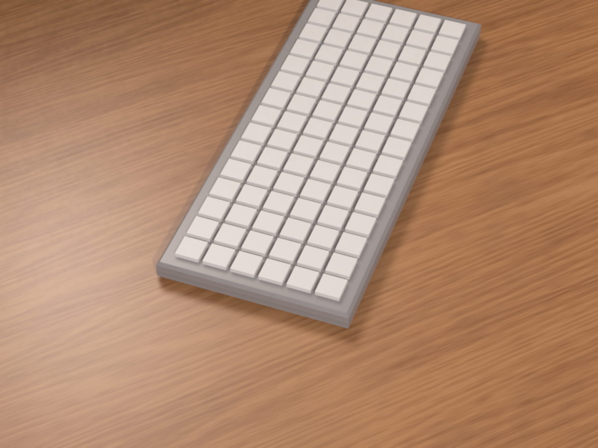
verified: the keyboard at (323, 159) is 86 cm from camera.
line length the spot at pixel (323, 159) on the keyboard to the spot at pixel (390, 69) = 9 cm
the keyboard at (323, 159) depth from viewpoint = 86 cm
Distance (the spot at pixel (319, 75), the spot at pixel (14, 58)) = 19 cm
